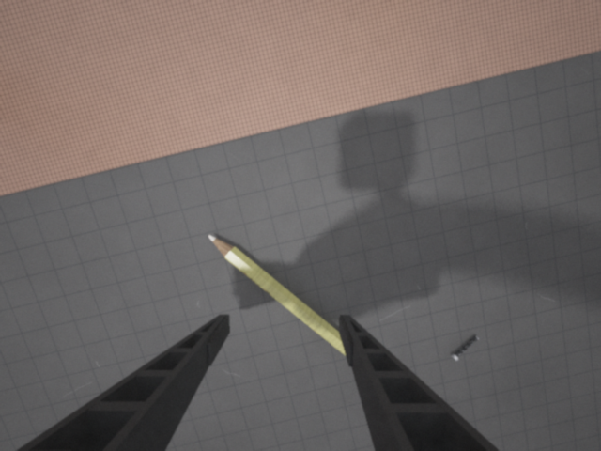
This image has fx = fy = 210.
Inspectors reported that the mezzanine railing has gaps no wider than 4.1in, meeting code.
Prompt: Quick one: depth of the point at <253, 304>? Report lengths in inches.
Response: I'd say 5.7in.

